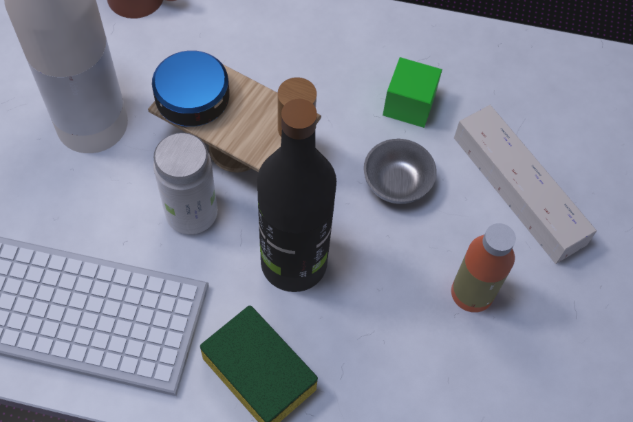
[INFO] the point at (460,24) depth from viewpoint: 1.191 m
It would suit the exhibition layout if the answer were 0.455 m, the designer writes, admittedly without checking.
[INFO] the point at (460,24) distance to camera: 1.191 m
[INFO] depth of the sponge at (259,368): 0.922 m
